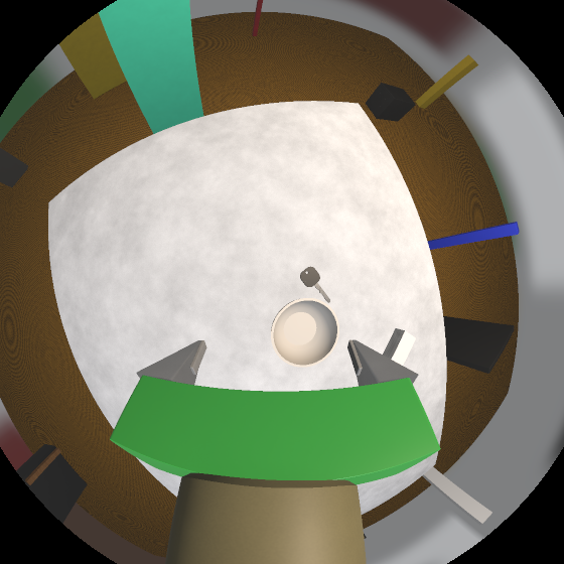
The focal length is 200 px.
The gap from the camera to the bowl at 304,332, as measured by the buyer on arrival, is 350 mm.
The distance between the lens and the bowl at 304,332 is 350 mm.
